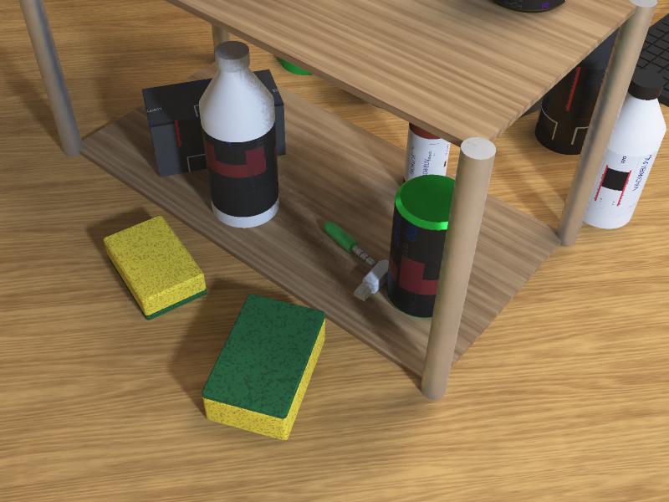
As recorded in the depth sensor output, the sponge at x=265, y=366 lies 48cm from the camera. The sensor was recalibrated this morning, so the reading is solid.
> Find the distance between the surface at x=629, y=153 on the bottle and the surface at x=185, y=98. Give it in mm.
It comes to 329 millimeters.
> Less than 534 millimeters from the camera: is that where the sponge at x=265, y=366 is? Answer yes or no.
Yes
